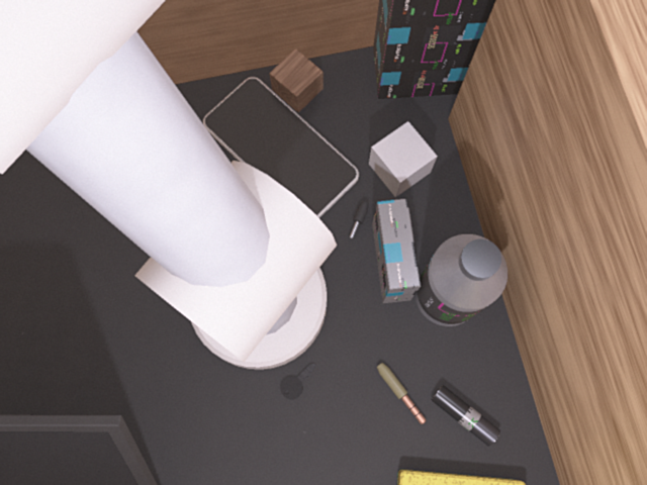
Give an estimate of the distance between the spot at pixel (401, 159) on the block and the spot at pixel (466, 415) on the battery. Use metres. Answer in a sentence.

Going straight from the spot at pixel (401, 159) on the block to the spot at pixel (466, 415) on the battery covers 0.243 metres.

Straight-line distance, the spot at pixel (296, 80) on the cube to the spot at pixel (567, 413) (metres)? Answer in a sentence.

The vector from the spot at pixel (296, 80) on the cube to the spot at pixel (567, 413) has a length of 0.393 metres.

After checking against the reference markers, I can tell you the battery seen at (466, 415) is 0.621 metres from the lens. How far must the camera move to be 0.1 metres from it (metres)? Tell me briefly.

It works out to 0.521 metres.

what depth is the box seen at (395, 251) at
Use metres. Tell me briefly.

The box seen at (395, 251) sits 0.603 metres from the camera.

